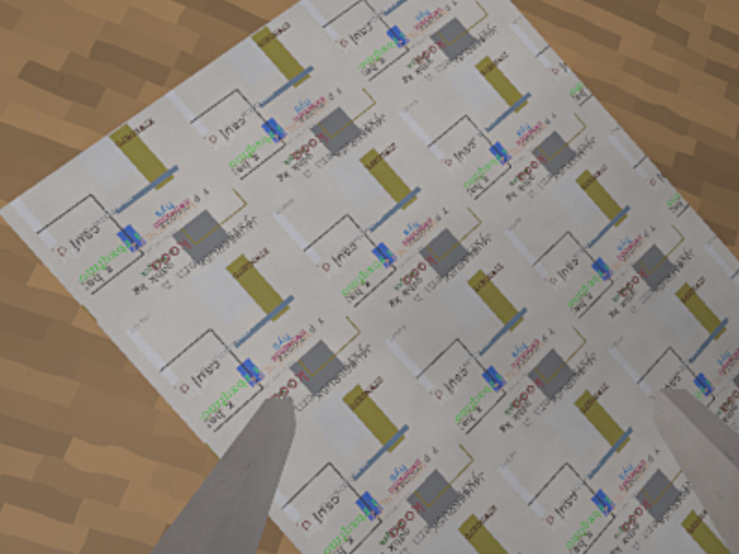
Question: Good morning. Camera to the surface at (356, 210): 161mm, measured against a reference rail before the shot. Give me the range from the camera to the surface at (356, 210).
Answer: The camera is 161mm from the surface at (356, 210).

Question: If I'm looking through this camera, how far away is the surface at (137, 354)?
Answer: The camera is 156mm from the surface at (137, 354).

